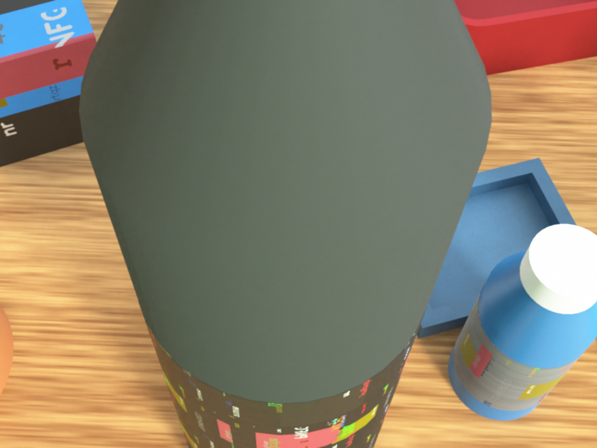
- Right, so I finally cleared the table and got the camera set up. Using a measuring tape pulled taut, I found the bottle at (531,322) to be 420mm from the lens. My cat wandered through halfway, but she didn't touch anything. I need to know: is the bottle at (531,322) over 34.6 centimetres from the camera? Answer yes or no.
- yes
